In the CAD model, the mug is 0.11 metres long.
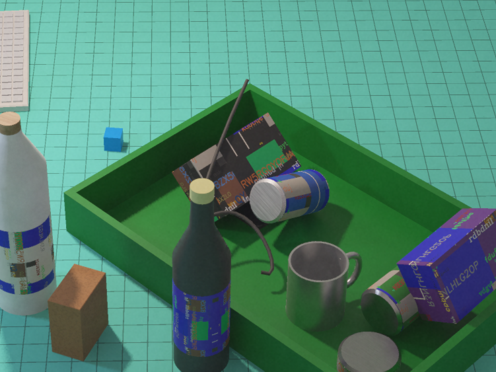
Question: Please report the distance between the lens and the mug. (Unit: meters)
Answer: 1.68

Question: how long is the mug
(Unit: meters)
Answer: 0.11

